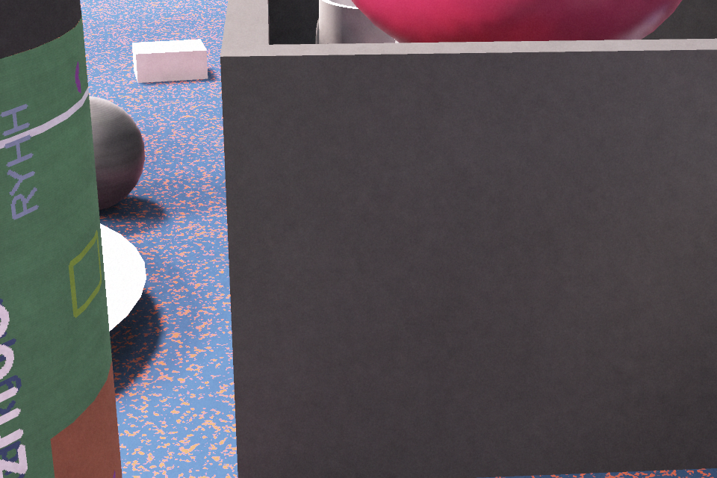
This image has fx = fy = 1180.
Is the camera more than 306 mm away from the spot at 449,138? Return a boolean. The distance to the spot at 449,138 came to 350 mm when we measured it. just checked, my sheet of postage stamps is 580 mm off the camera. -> true
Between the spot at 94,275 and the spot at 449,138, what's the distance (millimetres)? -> 155 mm
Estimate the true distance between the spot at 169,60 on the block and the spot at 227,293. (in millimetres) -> 374 mm
